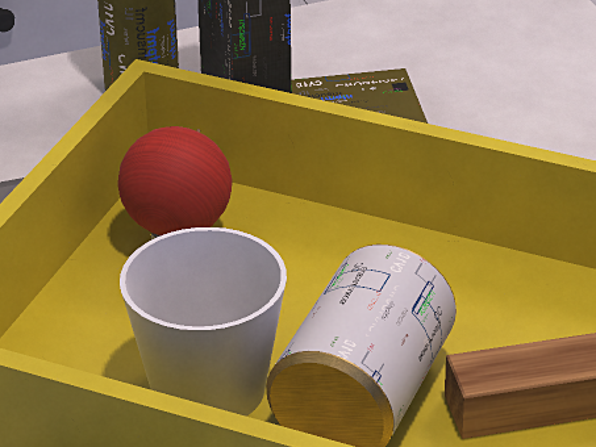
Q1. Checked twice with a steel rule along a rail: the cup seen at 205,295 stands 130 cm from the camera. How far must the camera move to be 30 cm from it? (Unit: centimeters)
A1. Going by the figure you gave, it's 100 cm.

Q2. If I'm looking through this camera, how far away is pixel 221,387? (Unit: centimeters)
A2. It's 123.8 cm away.

